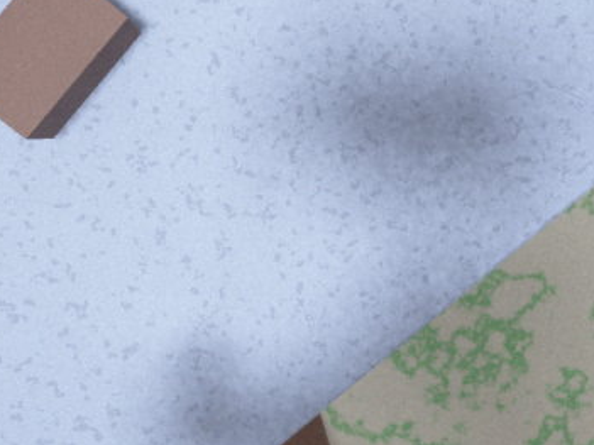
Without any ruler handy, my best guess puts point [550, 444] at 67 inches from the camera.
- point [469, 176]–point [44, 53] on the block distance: 6 inches.
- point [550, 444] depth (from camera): 51 inches.
